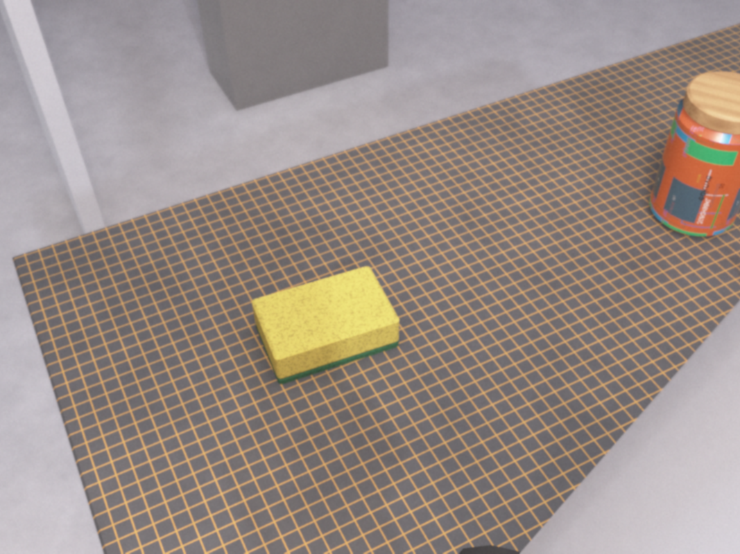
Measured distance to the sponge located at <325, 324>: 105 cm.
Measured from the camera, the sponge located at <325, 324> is 105 cm away.
